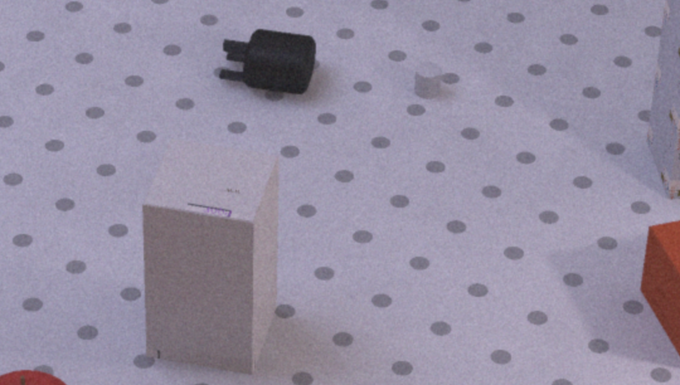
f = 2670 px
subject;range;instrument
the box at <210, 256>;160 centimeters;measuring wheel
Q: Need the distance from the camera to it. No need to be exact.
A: 160 centimeters
